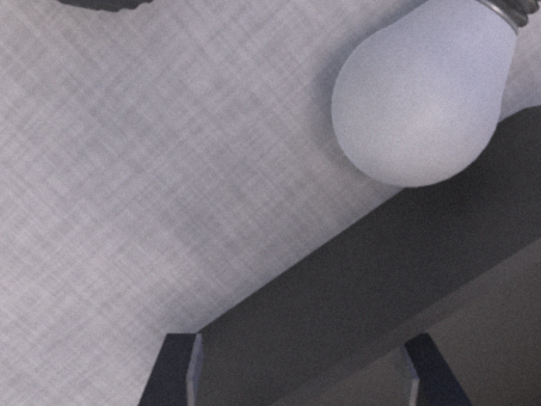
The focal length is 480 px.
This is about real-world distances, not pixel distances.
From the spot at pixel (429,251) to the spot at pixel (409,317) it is 0.026 m.
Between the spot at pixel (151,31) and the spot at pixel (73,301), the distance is 0.115 m.
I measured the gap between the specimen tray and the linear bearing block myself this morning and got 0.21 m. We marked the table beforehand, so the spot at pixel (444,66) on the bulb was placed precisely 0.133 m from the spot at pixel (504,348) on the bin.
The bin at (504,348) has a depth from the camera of 0.201 m.
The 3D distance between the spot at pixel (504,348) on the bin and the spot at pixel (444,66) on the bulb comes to 0.133 m.
